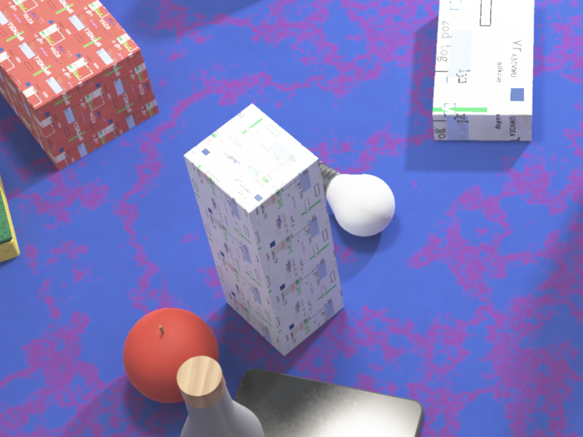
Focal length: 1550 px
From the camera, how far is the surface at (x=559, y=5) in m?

Seen from the camera, the surface at (x=559, y=5) lies at a depth of 1.471 m.

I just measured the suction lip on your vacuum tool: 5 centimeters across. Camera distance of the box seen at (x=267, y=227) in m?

The depth at the box seen at (x=267, y=227) is 1.147 m.

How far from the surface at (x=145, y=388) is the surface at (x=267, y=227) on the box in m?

As the crow flies, the surface at (x=267, y=227) on the box to the surface at (x=145, y=388) is 0.186 m.

